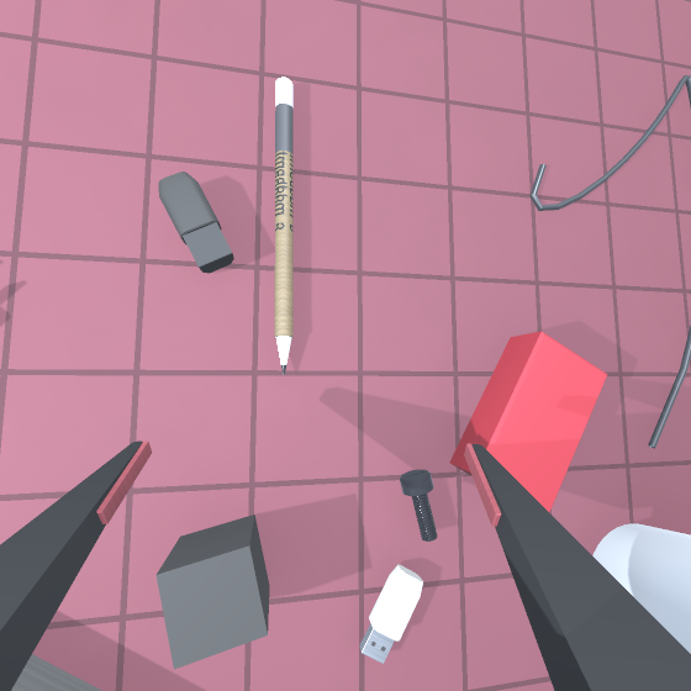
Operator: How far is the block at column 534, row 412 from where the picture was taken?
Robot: 16.9 centimeters
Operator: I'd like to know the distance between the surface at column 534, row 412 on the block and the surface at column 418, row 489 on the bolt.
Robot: 6.5 centimeters
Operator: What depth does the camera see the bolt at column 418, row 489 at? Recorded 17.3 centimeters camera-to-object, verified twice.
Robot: 17.3 centimeters
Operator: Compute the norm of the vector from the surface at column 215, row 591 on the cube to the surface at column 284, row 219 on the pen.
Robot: 16.2 centimeters
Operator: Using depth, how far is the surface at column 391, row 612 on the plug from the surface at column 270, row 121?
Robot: 25.4 centimeters
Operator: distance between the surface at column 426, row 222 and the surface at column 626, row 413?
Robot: 16.5 centimeters
